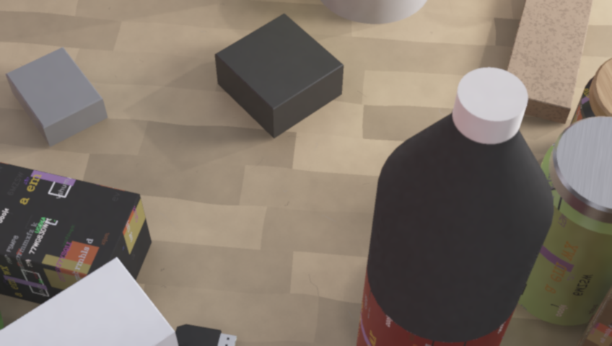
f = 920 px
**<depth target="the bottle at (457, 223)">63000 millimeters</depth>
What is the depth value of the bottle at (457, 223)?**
63000 millimeters can't be right. It looks like about 421 millimeters.

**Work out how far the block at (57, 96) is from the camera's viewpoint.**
Approximately 758 millimeters.

